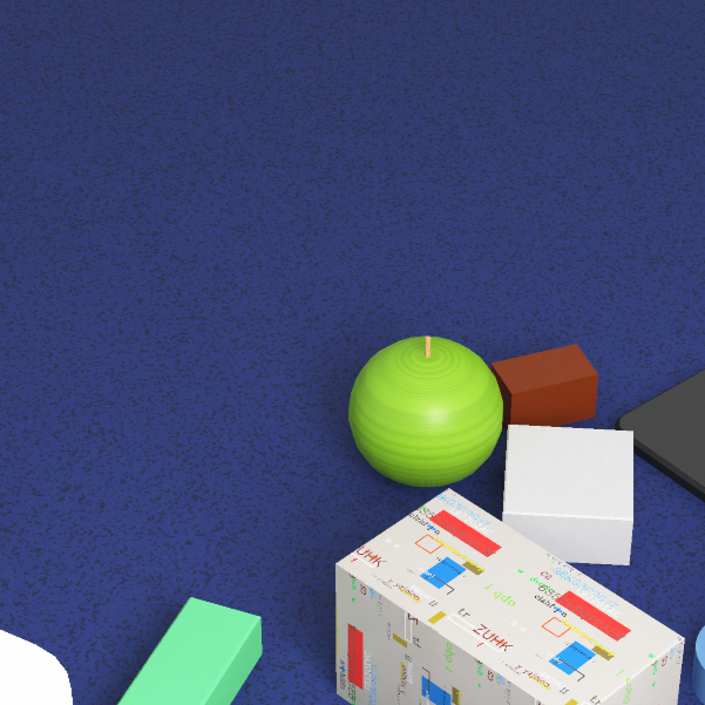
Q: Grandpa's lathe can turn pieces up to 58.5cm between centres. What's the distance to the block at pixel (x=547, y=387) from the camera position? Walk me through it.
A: Real size: about 4.8 cm
Opposite edges: (502, 399), (597, 378)
Size in the image = sqrt((597 - 502)^2 + (399 - 378)^2) = 97 px
Focal length: about 2570 px
Depth = focal length * real size / size in the image = 2570 * 4.8 / 97 = 127.2 cm
